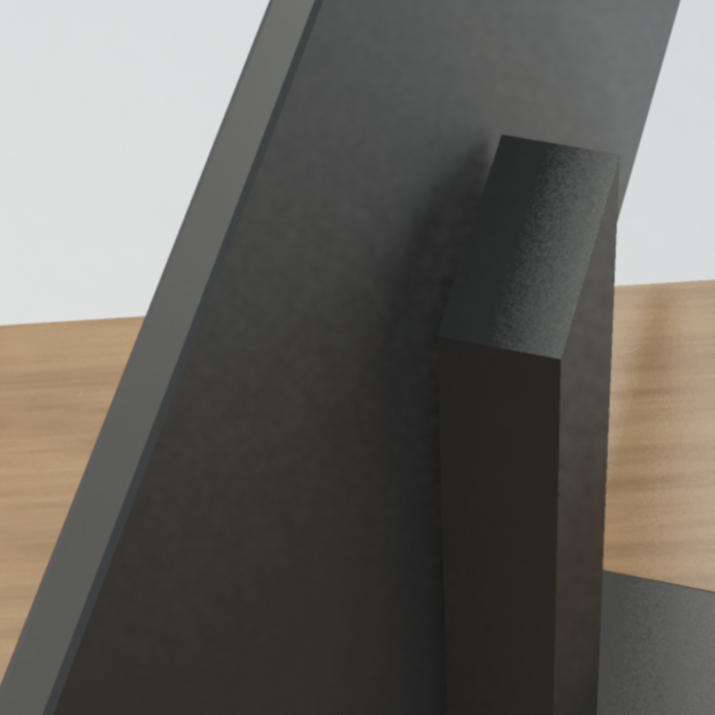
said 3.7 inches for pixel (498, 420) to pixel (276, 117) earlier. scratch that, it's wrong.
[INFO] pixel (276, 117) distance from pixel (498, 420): 7.4 inches
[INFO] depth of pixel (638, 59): 34.6 inches
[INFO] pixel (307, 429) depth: 20.9 inches
